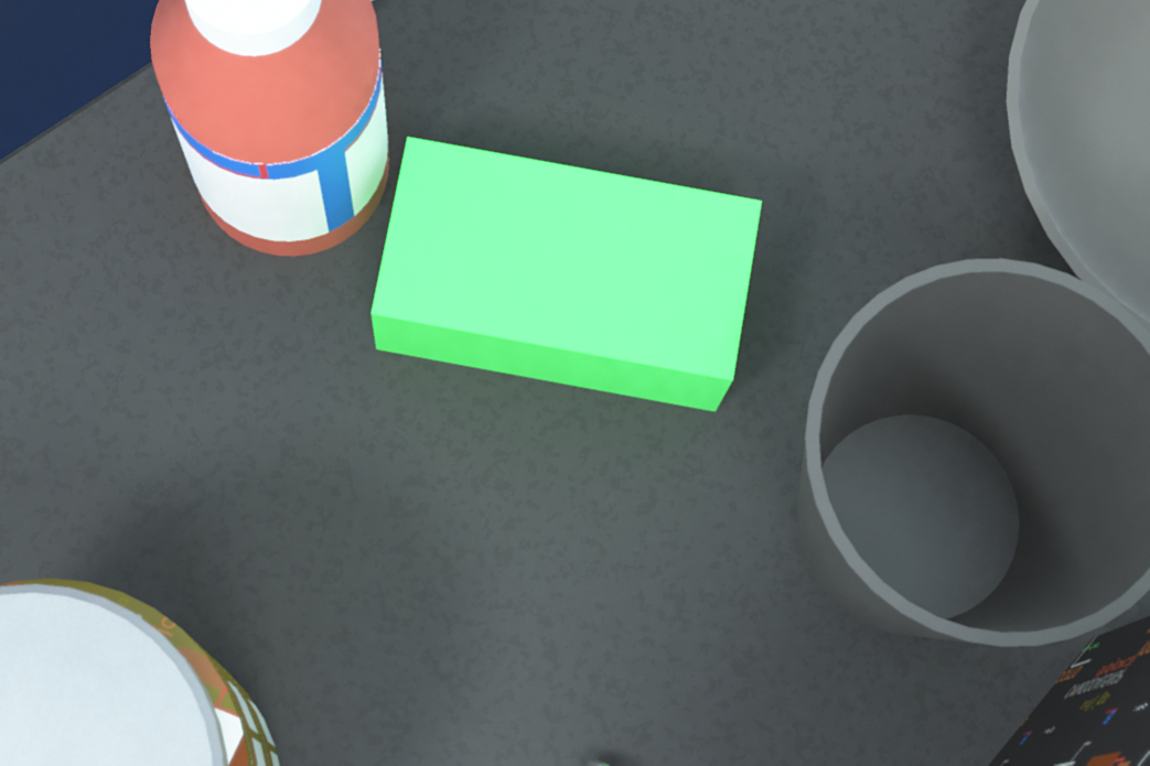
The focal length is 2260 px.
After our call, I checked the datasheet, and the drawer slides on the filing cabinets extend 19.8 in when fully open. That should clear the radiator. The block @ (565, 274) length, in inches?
Approx. 3.6 in.
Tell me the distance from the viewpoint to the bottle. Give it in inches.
Approx. 19.9 in.
